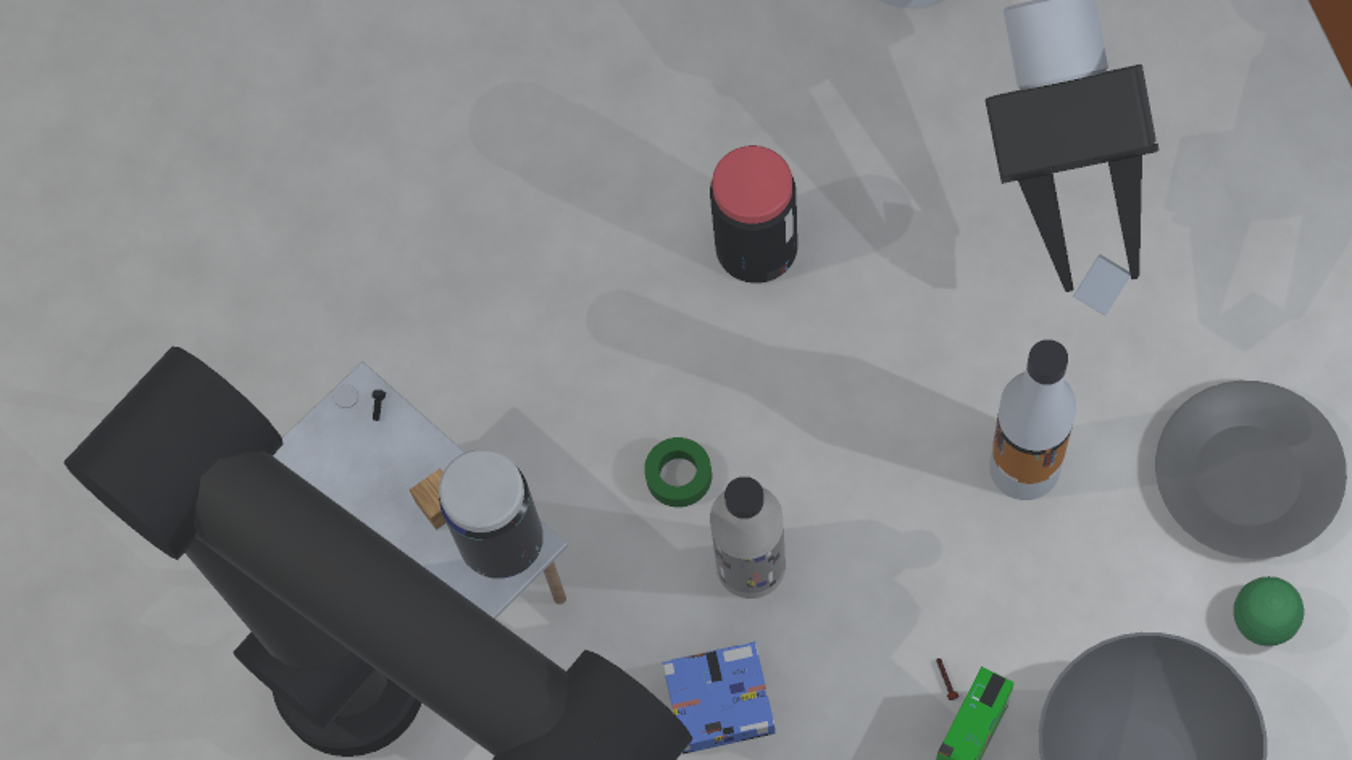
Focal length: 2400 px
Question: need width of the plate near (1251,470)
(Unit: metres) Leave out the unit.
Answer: 0.16

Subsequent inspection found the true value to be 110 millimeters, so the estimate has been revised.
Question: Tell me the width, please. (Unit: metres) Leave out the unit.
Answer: 0.11

